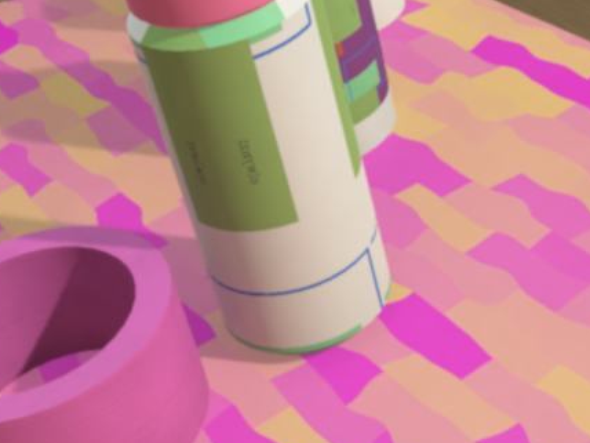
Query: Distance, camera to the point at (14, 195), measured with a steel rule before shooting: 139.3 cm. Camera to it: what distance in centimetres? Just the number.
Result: 139.3
